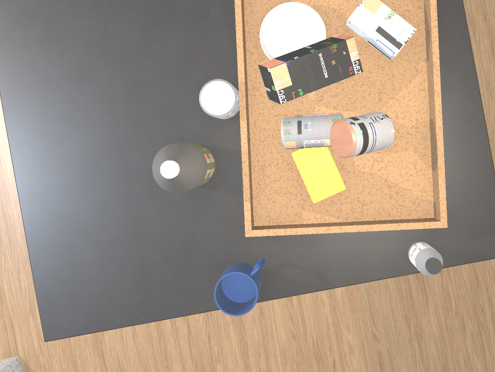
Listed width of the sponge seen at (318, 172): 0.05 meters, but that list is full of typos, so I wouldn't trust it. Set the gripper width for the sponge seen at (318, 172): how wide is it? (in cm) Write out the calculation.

Distance ~ 151.8 cm
Edge pixels: (302, 178), (335, 163)
Span in pixels = sqrt((335 - 302)**2 + (178 - 163)**2) = 36 px
Focal length ~ 750 px
Real span = distance * span in pixels / focal length = 151.8 * 36 / 750 = 7.3 cm
